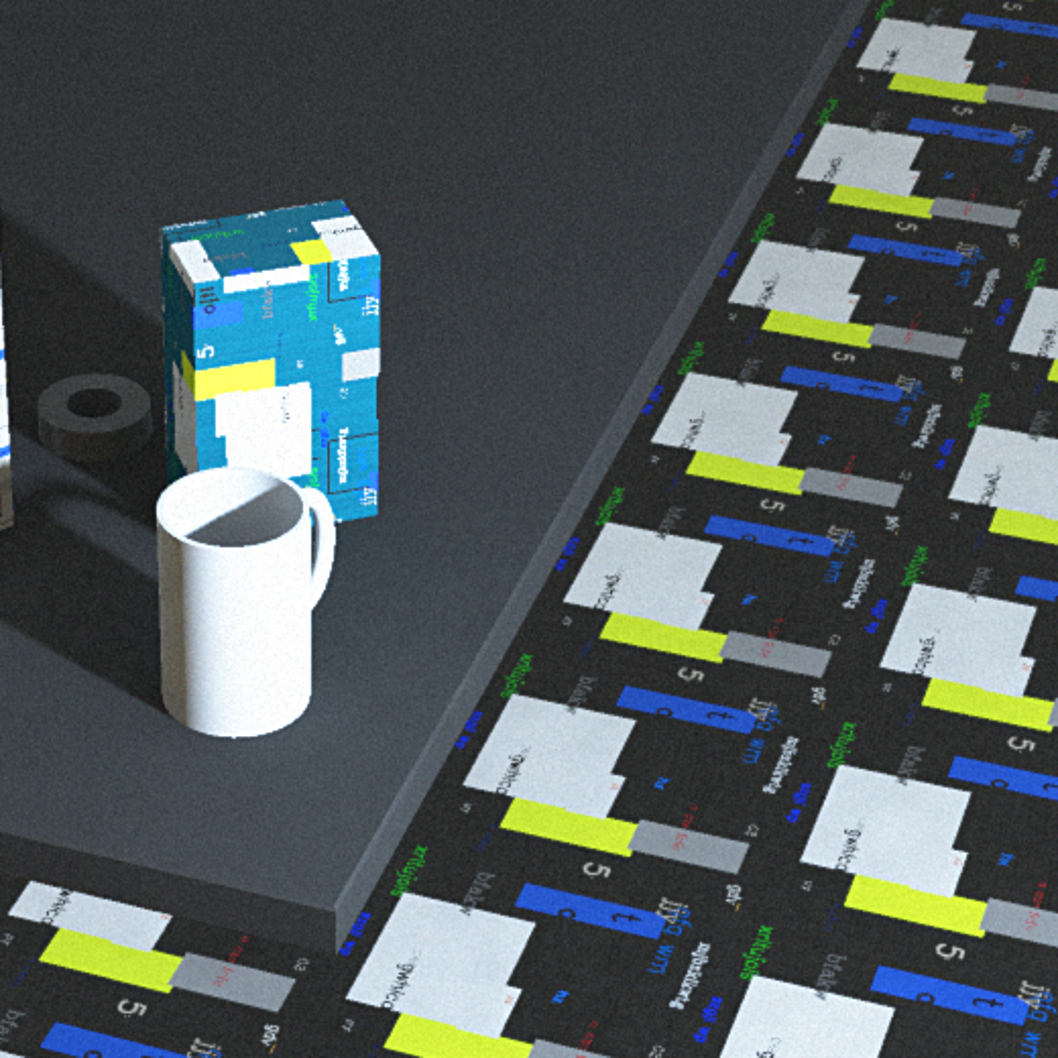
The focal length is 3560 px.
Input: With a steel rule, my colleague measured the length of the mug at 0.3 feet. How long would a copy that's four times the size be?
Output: 1.2 feet.
